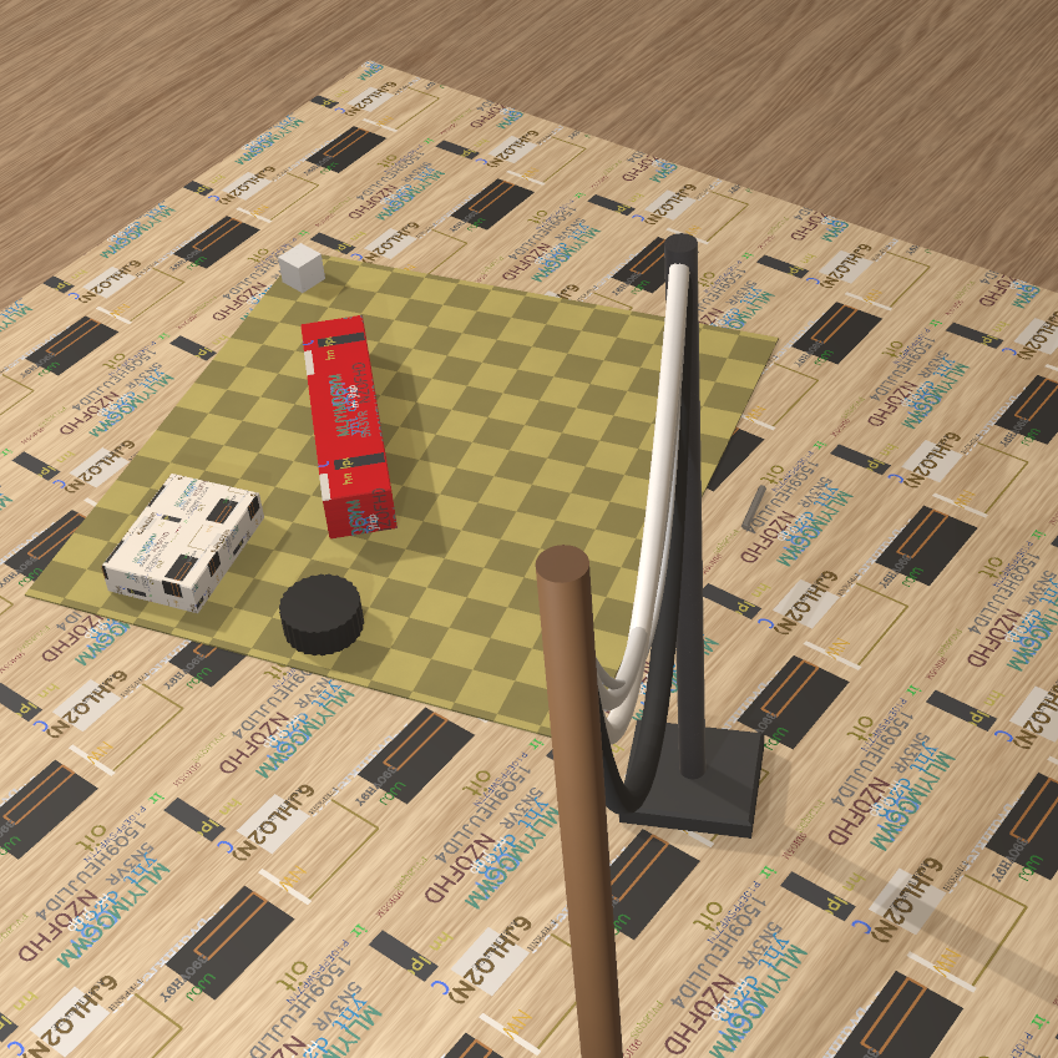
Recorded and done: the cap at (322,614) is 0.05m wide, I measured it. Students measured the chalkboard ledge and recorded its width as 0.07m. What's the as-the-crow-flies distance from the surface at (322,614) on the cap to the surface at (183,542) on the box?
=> Straight line: 0.12m.
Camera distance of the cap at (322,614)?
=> Depth: 1.23m.
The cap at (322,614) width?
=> 0.05m
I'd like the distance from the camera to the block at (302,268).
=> 1.52m.
